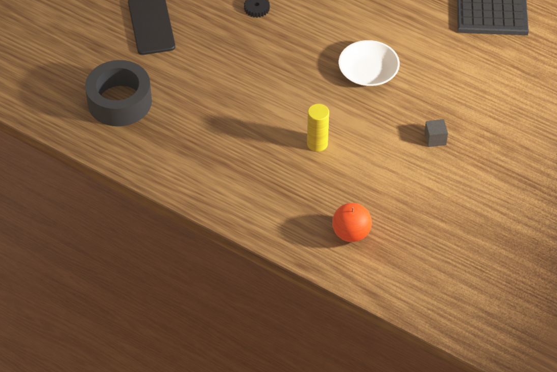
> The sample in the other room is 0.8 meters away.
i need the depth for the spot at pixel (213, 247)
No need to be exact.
3.4 meters
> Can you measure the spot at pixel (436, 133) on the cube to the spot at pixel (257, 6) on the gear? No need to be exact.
0.5 meters
